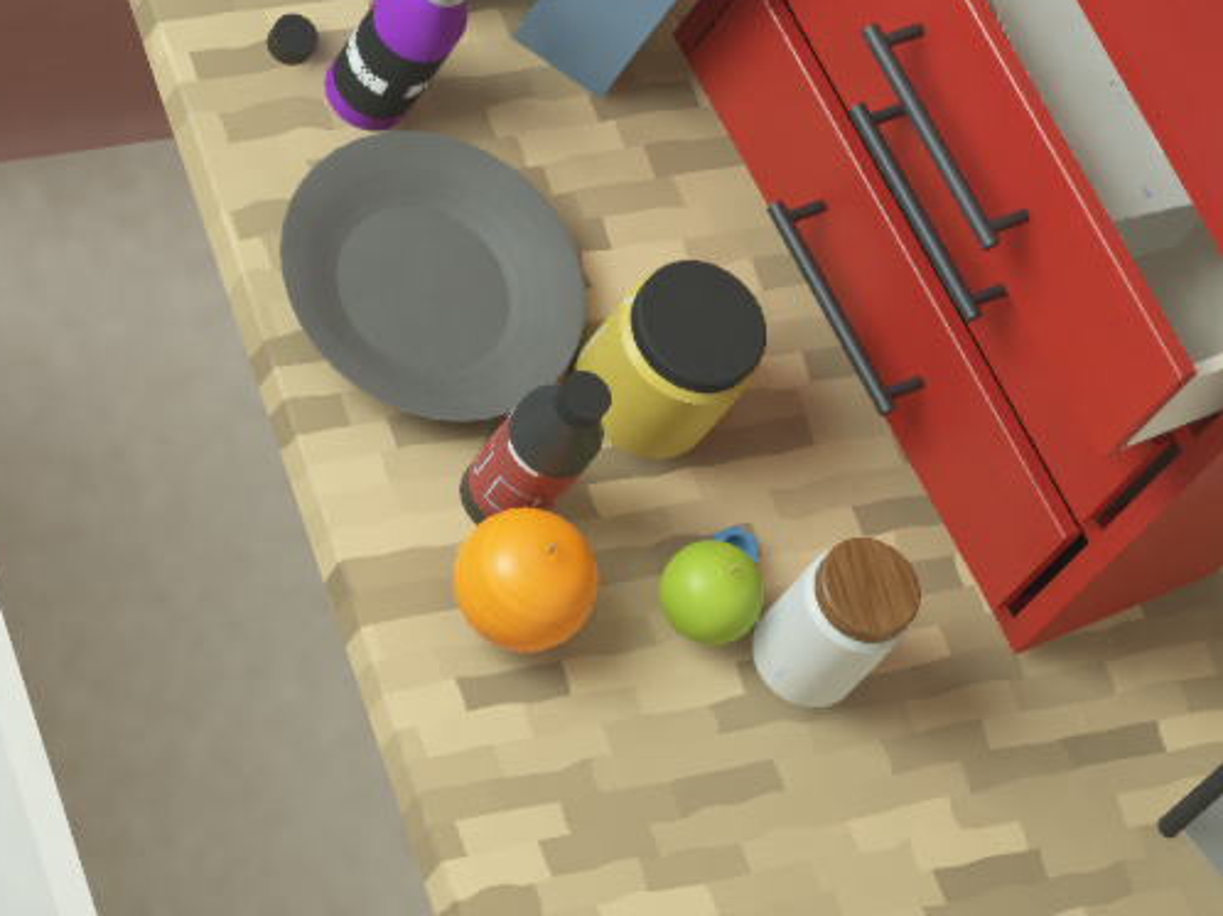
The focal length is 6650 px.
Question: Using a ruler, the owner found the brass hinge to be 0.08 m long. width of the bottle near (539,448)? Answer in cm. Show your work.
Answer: Distance ≈ 374.7 cm
Edges: (503, 422), (573, 480)
Span in the image = √((573 − 503)² + (480 − 422)²) = 91 px
Real span = distance × span in the image / focal length = 374.7 × 91 / 6650 = 5.1 cm
